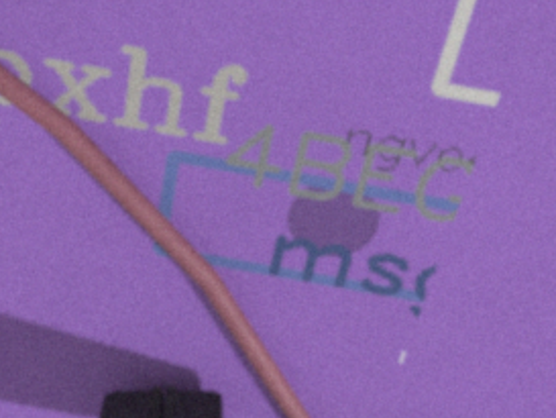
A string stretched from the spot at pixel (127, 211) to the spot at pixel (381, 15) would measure 40 millimetres.
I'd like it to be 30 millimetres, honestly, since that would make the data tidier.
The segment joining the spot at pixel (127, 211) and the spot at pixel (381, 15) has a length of 40 millimetres.
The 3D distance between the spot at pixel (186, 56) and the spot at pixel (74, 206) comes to 27 millimetres.
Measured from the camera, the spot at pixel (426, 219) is 98 millimetres away.
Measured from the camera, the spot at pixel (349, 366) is 112 millimetres away.
